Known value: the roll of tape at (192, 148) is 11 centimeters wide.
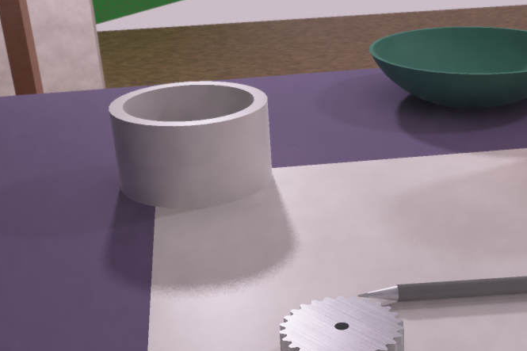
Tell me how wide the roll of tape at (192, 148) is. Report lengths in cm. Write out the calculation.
Physical size ≈ 11.0 cm (from the question)
No estimate is needed, so the answer is 11.0 cm.
